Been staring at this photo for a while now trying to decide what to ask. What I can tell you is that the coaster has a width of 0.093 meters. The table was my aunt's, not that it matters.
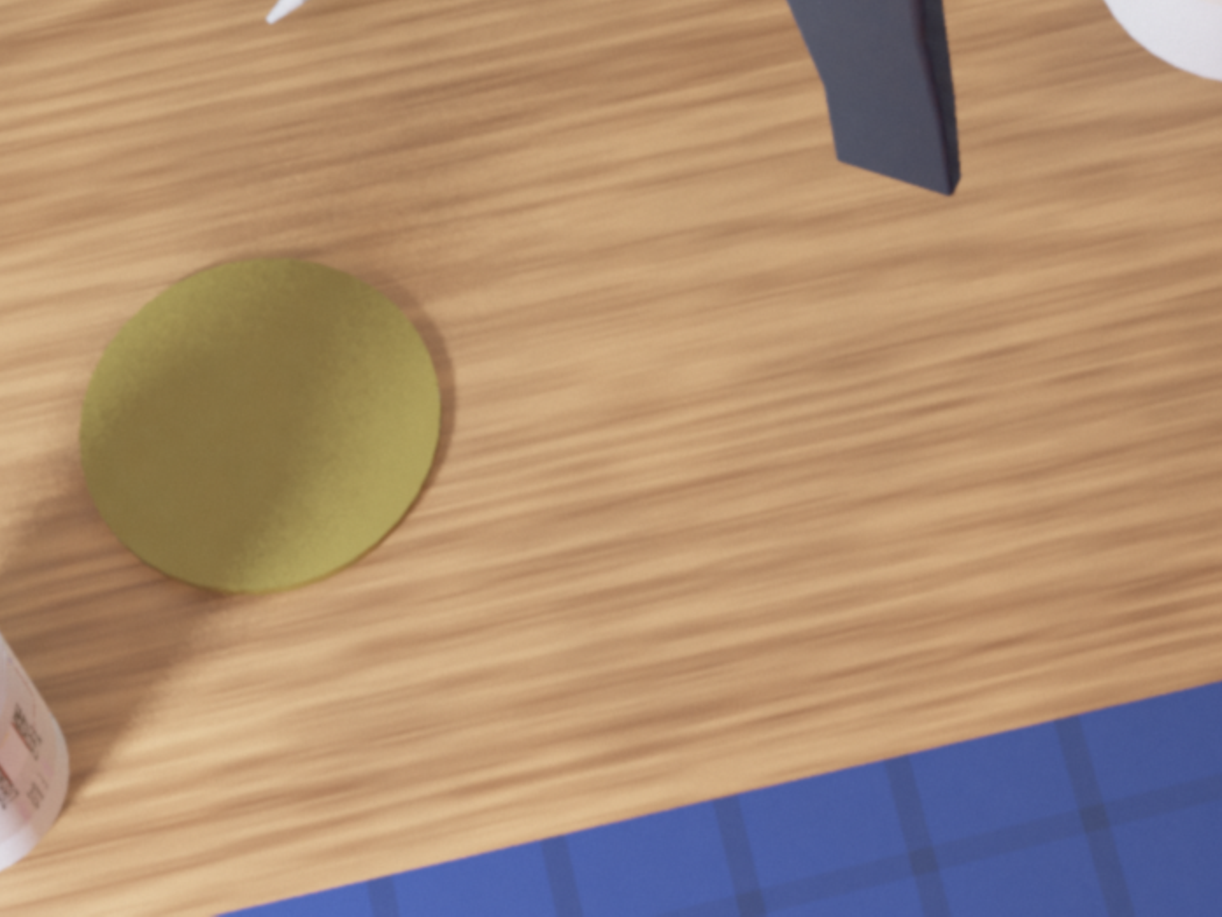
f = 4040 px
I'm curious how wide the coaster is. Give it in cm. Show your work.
Physical size = 9.3 cm (from the question)
No estimate is needed, so the answer is 9.3 cm.
